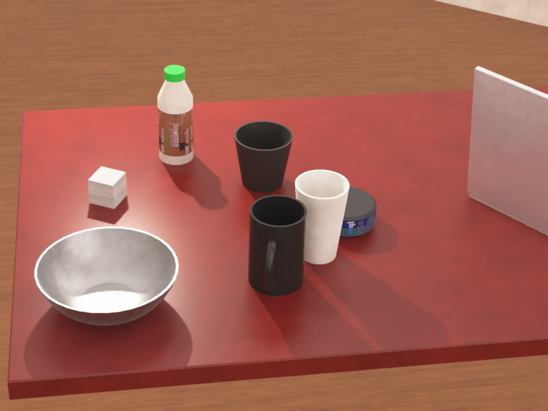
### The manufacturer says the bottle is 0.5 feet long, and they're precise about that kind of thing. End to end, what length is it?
0.5 feet

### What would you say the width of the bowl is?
about 0.6 feet

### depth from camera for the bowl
about 4.8 feet

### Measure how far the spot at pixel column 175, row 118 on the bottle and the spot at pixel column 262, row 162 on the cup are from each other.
about 0.5 feet

